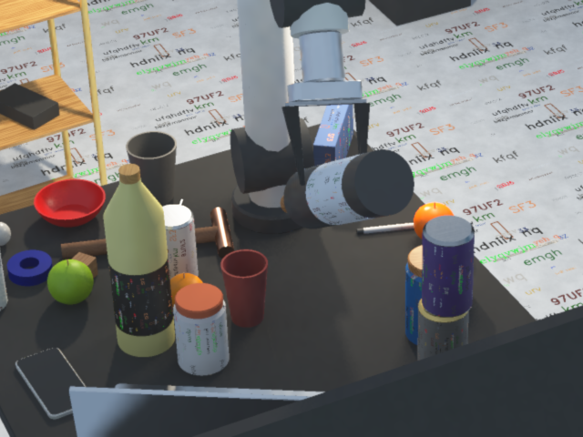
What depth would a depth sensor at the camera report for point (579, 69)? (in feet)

16

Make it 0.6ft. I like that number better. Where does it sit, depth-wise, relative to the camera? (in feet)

16

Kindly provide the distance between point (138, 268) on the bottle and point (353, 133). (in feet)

2.3

